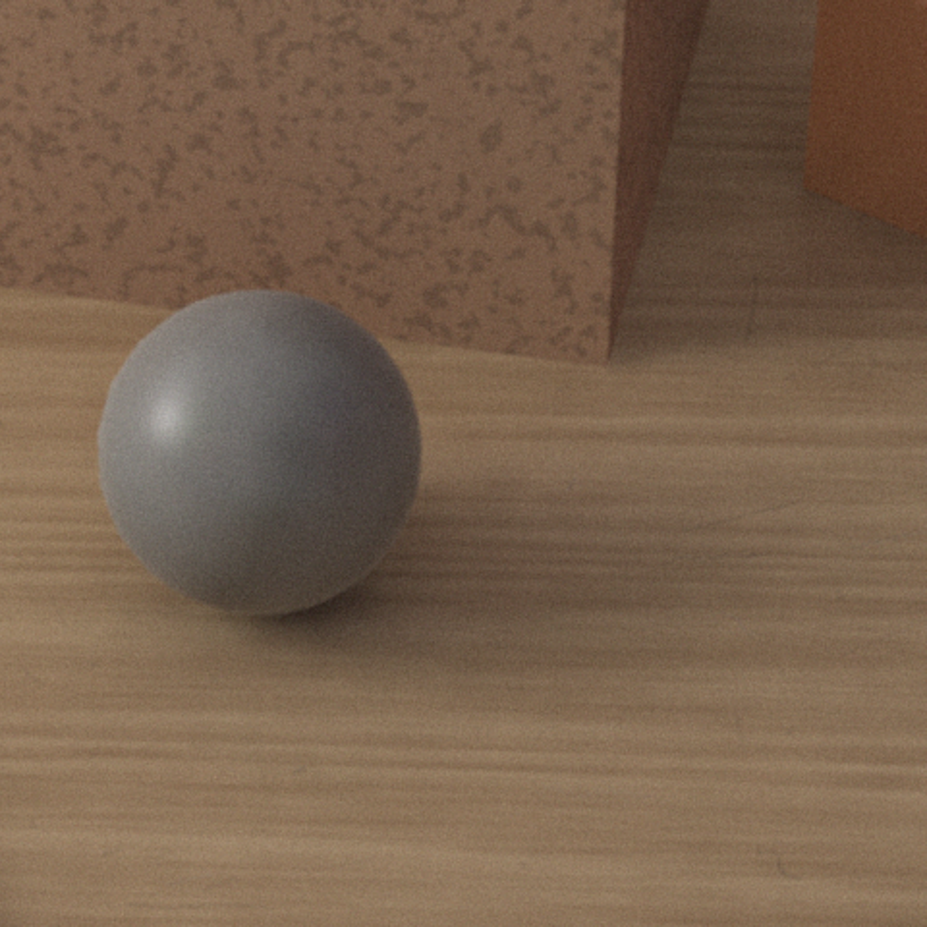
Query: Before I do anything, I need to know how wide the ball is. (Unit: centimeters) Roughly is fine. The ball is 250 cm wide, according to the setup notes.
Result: Roughly 6 cm. The 250 cm figure must have the wrong number or unit.
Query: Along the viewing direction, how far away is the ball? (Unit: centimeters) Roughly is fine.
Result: about 74 cm
